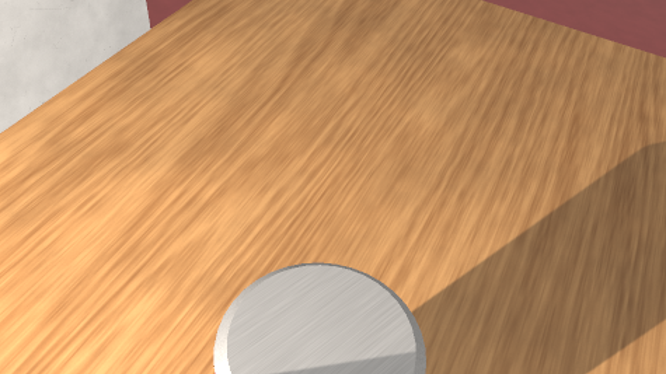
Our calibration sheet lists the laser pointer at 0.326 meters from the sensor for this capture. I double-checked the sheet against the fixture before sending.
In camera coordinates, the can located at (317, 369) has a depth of 0.171 meters.
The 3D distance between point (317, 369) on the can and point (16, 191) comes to 0.282 meters.
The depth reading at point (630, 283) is 0.359 meters.
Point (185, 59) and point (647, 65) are 0.412 meters apart.
